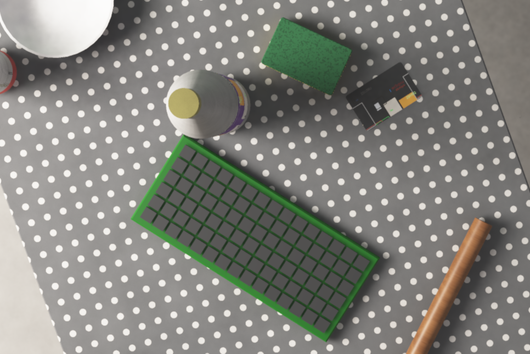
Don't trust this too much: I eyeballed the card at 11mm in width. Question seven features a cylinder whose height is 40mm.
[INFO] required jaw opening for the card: 53mm.
